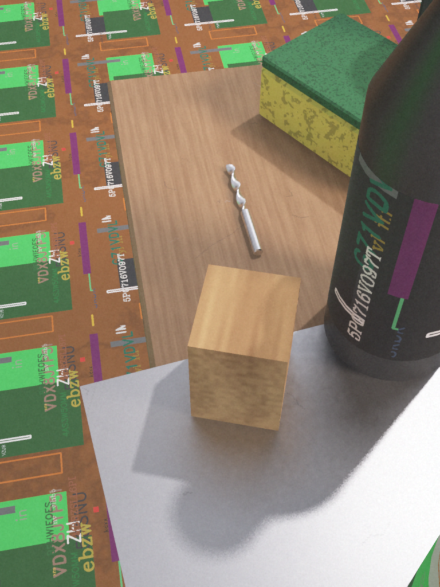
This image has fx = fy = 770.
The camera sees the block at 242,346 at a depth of 261 millimeters.
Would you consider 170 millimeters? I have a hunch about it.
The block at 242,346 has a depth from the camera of 261 millimeters.
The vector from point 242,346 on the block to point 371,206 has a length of 63 millimeters.
